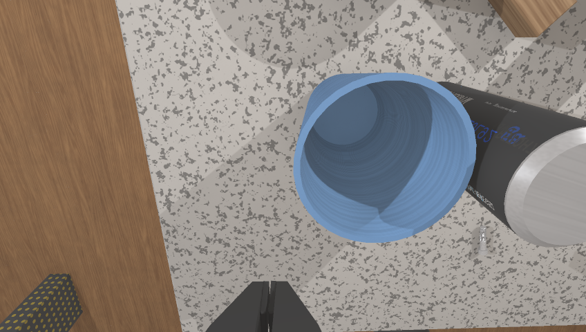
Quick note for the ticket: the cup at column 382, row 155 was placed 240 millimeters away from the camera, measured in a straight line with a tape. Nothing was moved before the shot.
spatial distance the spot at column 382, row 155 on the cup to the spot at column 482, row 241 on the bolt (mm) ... 166
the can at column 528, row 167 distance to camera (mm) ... 135
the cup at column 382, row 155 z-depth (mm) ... 240
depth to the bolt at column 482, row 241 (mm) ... 318
